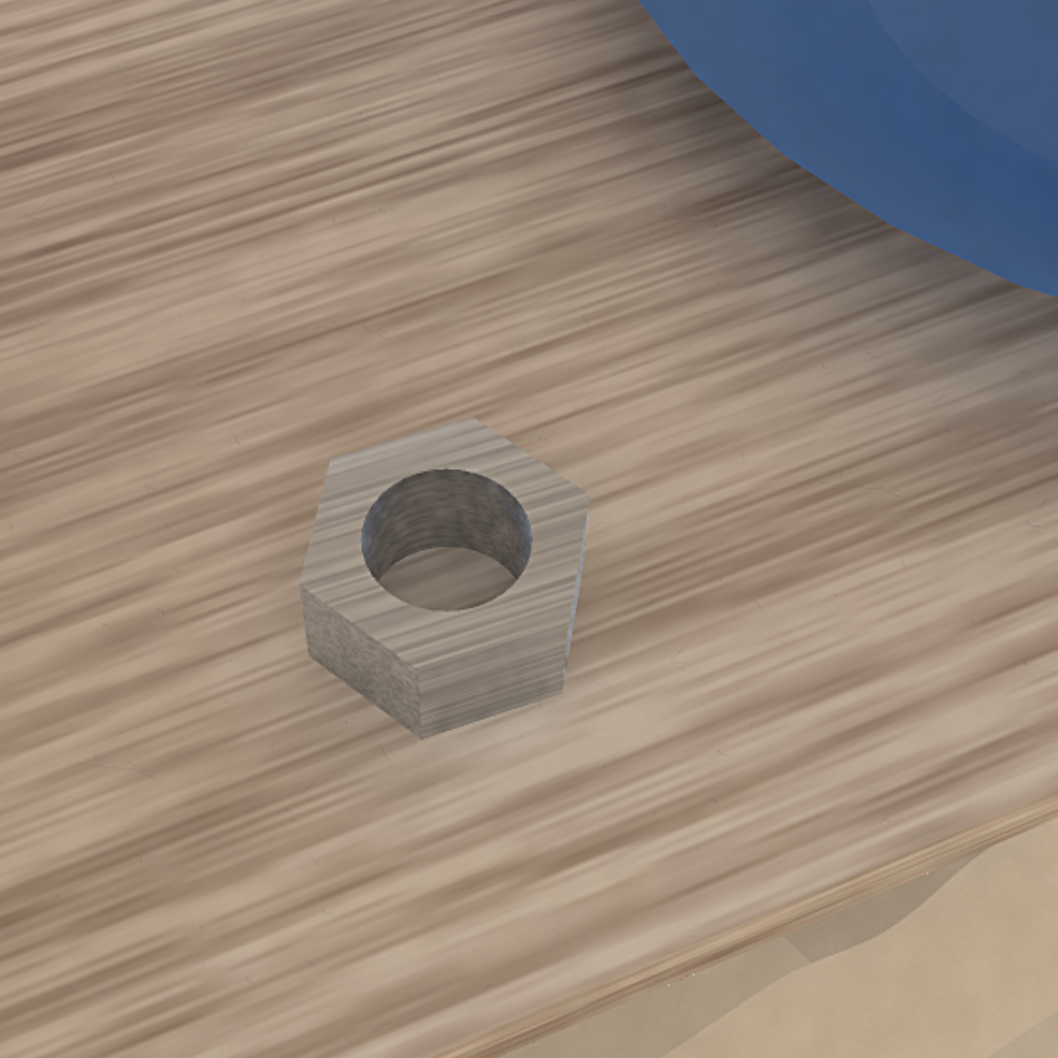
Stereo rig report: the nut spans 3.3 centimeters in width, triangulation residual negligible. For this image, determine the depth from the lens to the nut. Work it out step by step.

Actual size ≈ 3.3 cm (from the question)
Edge pixels: (305, 554), (577, 600)
Apparent size = √((577 − 305)² + (600 − 554)²) = 276 px
Focal length ≈ 1910 px
Depth = focal length × actual size ÷ apparent size = 1910 × 3.3 ÷ 276 = 22.8 cm
